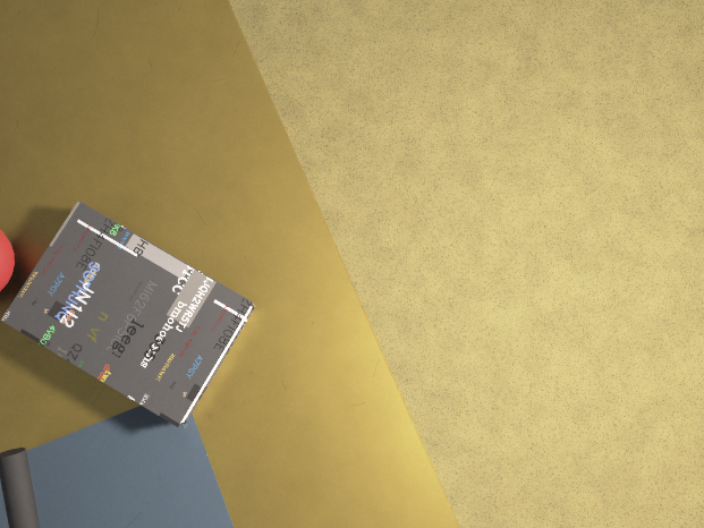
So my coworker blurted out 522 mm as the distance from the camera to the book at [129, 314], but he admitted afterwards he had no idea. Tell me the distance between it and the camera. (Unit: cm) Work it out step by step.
True span ≈ 18.6 cm
Opposite edges: (39, 259), (218, 366)
Span in pixels = sqrt((218 - 39)^2 + (366 - 259)^2) = 209 px
Focal length ≈ 630 px
Depth = focal length * true span / span in pixels = 630 * 18.6 / 209 = 56.1 cm
